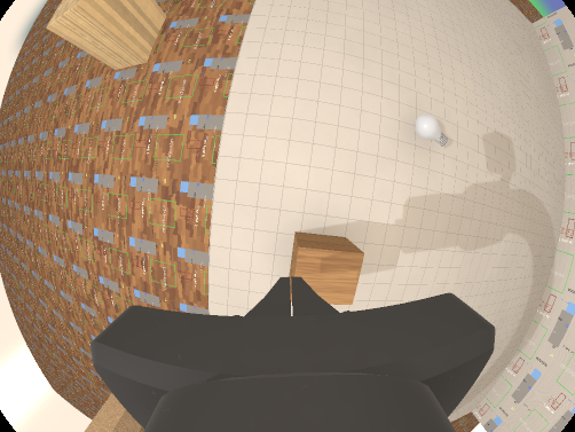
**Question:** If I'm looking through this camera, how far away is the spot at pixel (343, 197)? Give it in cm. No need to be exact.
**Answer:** 19

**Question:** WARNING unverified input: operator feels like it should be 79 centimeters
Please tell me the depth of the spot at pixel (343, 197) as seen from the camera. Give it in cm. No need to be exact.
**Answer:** 19

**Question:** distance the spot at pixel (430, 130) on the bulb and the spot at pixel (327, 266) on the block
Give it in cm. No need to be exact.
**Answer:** 15

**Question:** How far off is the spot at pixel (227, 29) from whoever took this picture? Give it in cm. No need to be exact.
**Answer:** 83

